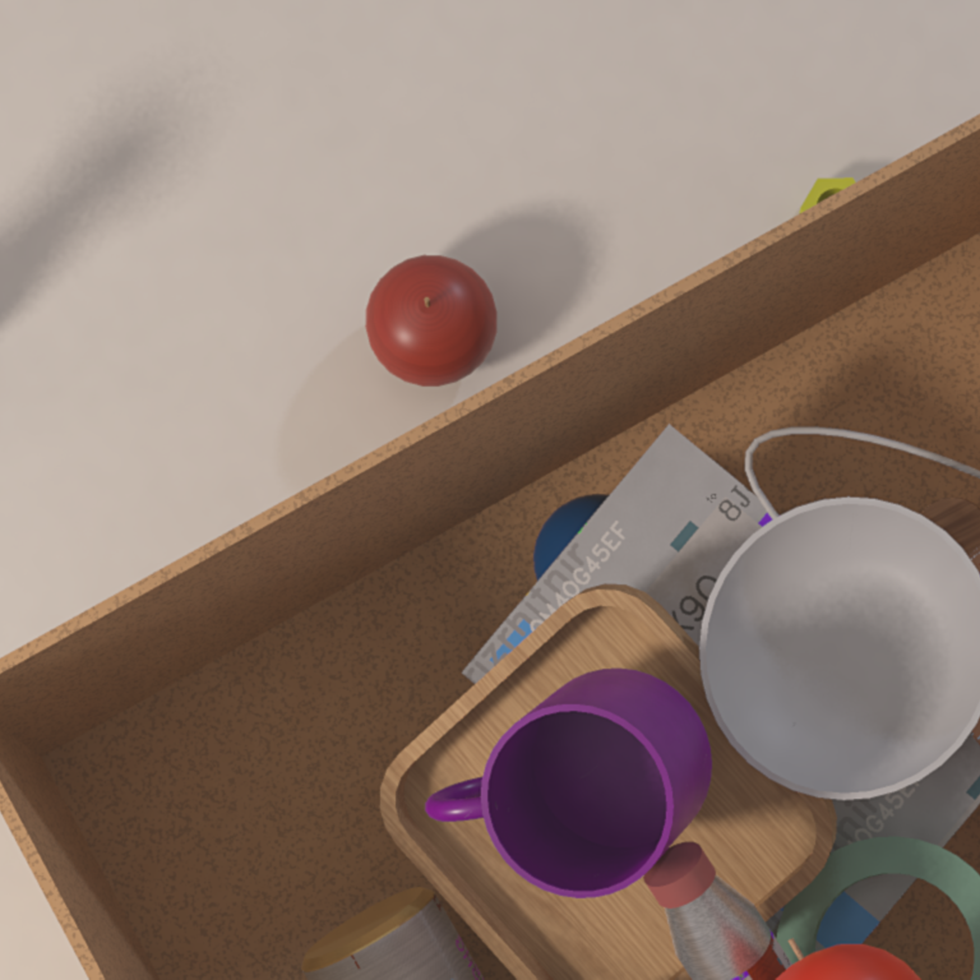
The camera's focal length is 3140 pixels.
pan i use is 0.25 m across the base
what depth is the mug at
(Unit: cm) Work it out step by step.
Actual size ≈ 11.5 cm
Edges: (506, 862), (689, 703)
Size in the image = sqrt((689 - 506)^2 + (862 - 703)^2) = 242 px
Depth = focal length * actual size / size in the image = 3140 * 11.5 / 242 = 149.2 cm
